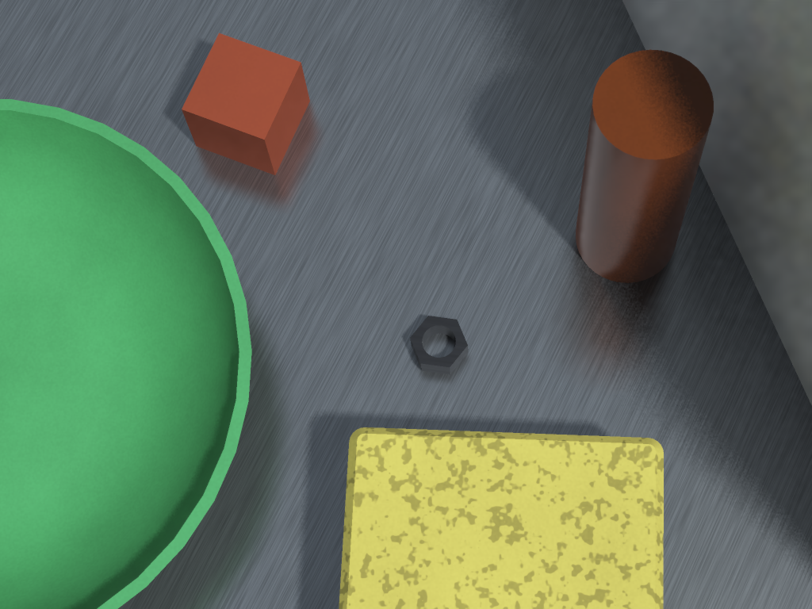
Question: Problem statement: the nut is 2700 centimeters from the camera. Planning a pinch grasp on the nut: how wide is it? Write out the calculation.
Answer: 2700 centimeters can't be right, so I'll go by the picture.
Depth: about 43.8 cm
Edges: (415, 354), (463, 335)
Size in the image = sqrt((463 - 415)^2 + (354 - 335)^2) = 52 px
Focal length: about 1730 px
Physical size = depth * size in the image / focal length = 43.8 * 52 / 1730 = 1.3 cm
